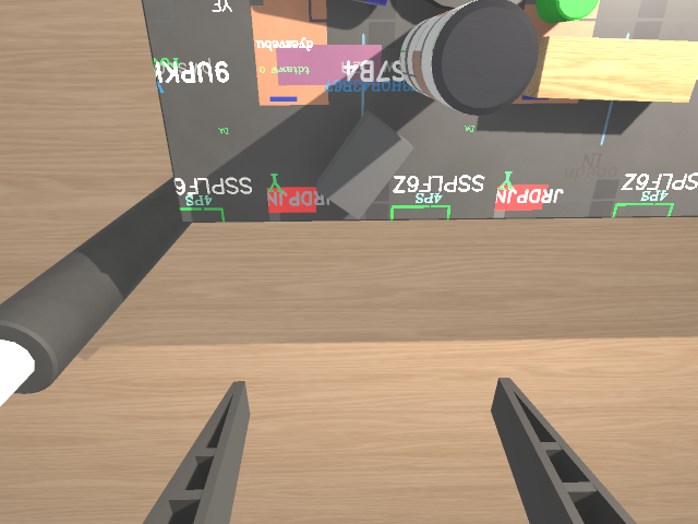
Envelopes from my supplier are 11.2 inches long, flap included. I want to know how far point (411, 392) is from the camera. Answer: 49.6 inches
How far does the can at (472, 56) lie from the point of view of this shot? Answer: 8.3 inches
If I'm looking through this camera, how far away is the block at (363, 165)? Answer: 13.2 inches
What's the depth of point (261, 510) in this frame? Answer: 58 inches
